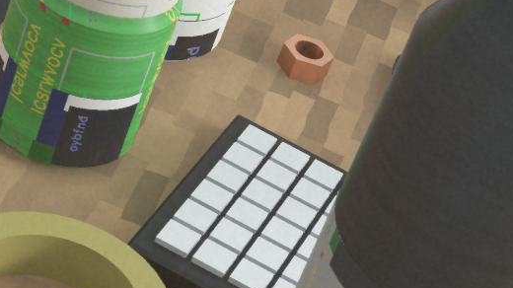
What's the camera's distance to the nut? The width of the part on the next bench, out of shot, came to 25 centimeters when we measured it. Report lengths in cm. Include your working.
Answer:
Actual size ≈ 2.9 cm
Opposite edges: (281, 50), (328, 69)
Apparent size = √((328 − 281)² + (69 − 50)²) = 51 px
Focal length ≈ 1690 px
Depth = focal length × actual size / apparent size = 1690 × 2.9 / 51 = 96.1 cm
